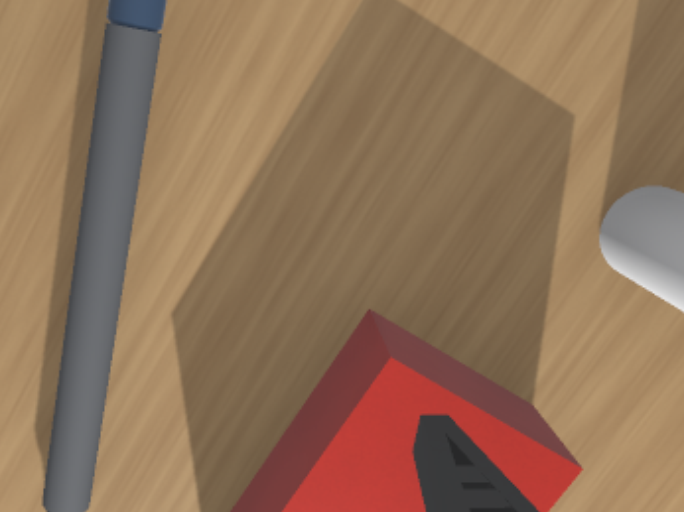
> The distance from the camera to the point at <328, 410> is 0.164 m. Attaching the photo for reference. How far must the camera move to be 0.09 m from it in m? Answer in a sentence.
Going by the figure you gave, it's 0.074 m.
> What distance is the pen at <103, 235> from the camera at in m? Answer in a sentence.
The pen at <103, 235> has a depth from the camera of 0.156 m.
